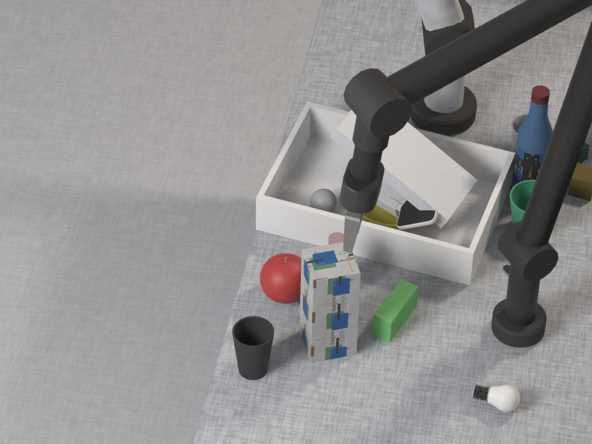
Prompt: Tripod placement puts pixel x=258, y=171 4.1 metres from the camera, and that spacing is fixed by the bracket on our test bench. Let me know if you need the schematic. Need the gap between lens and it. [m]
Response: 4.1 metres

